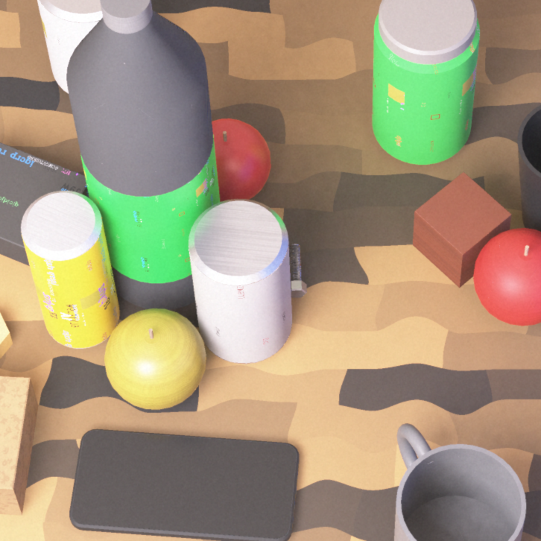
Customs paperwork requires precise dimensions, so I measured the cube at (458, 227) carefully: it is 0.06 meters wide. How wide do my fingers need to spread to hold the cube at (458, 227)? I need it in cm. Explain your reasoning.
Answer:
True size ≈ 6.0 cm (from the question)
There's nothing to calculate: the width is 6.0 cm.
